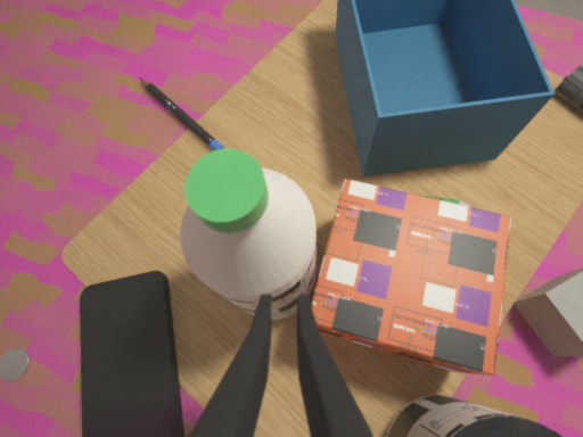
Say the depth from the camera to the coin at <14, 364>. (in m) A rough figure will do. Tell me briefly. About 0.29 m from the camera.
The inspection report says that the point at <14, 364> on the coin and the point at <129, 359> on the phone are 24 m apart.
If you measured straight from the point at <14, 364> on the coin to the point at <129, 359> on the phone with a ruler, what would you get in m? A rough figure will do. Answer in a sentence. About 0.09 m, going by the photo. Is 24 m a typo?
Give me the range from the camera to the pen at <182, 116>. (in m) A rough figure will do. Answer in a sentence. The pen at <182, 116> sits about 0.34 m away.
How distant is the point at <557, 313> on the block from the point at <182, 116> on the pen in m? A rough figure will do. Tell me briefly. Somewhere around 0.32 m.
